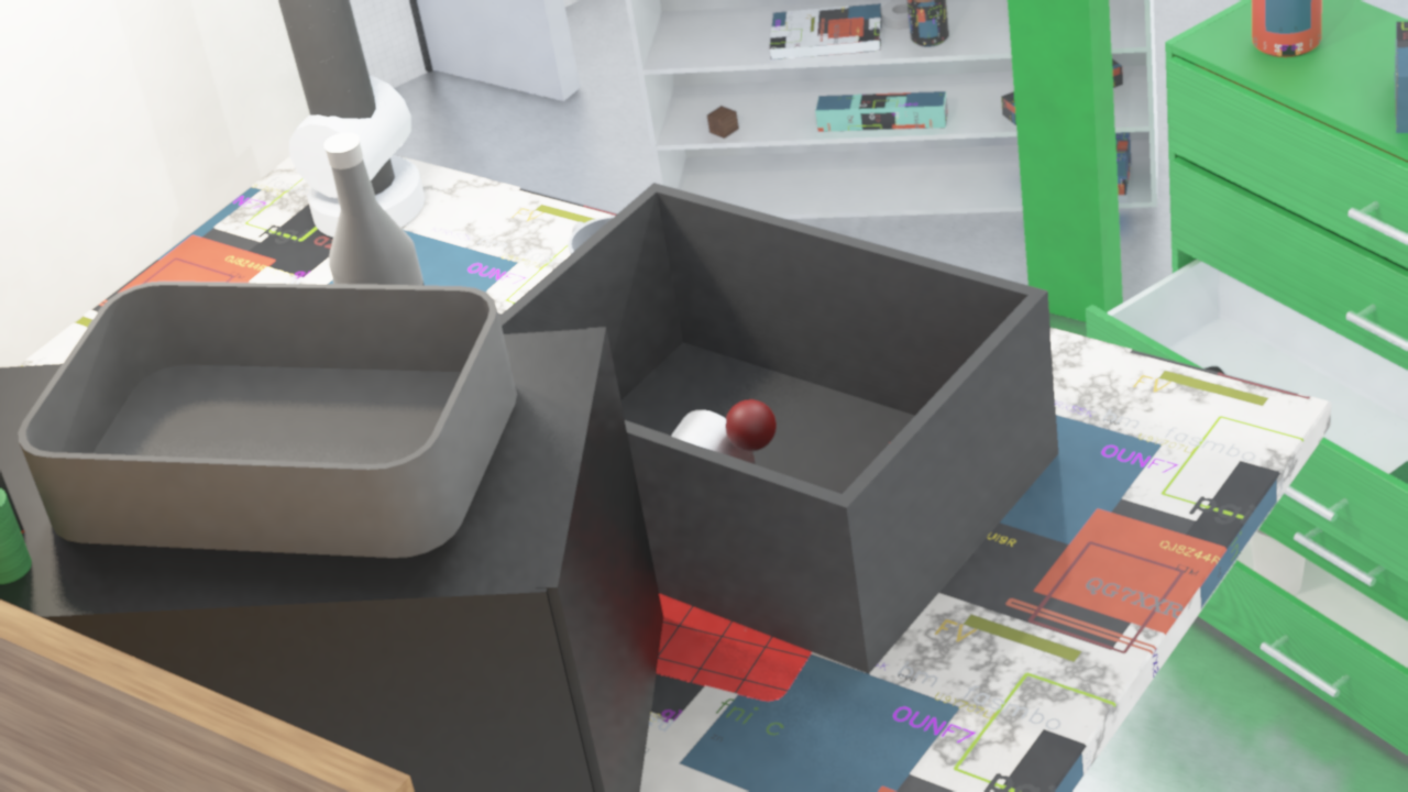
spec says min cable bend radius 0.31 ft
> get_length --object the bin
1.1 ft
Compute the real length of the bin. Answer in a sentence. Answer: You said it's 1.1 ft.
